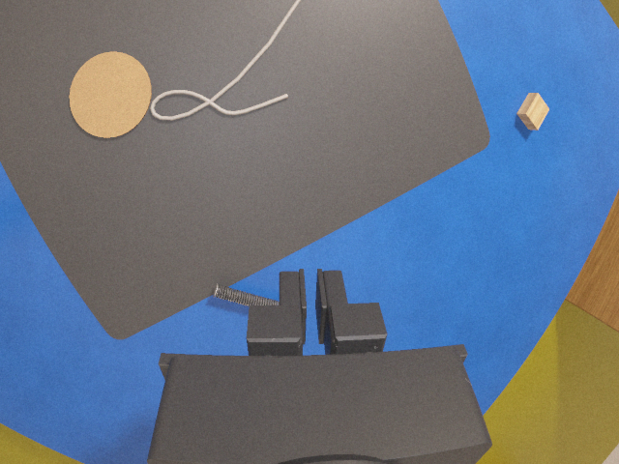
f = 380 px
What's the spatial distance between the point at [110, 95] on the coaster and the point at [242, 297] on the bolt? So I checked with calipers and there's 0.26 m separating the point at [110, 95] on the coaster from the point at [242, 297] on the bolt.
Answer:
0.26 m.
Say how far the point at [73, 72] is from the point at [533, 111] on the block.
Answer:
0.558 m.
